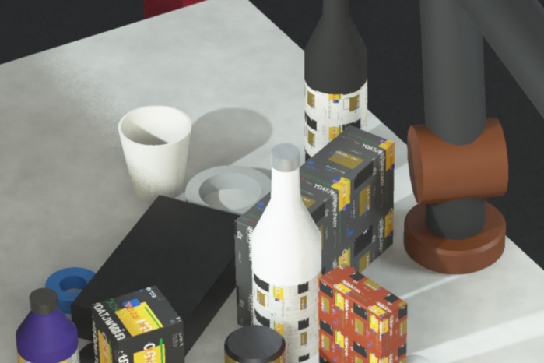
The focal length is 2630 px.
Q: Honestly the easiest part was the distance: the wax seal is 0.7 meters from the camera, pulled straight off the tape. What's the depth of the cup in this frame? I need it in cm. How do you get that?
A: Actual span: about 11.3 cm
Edge pixels: (151, 106), (165, 195)
Apparent span = sqrt((165 - 151)^2 + (195 - 106)^2) = 90 px
Distance from the camera = focal length * actual span / apparent span = 2630 * 11.3 / 90 = 330.2 cm
